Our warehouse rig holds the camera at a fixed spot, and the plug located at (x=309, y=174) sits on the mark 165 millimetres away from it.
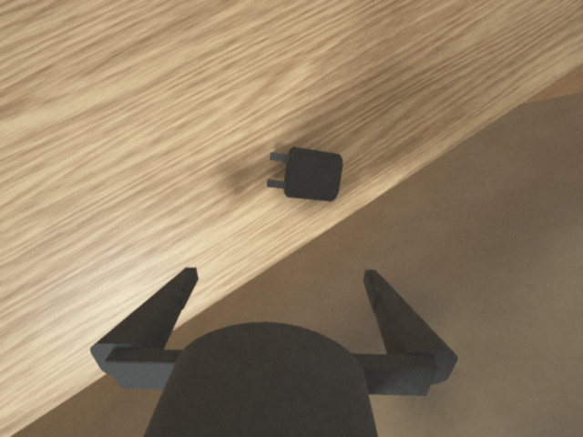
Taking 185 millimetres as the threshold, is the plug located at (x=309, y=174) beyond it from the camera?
No
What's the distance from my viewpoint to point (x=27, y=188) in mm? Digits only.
143
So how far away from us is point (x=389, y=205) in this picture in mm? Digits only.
368
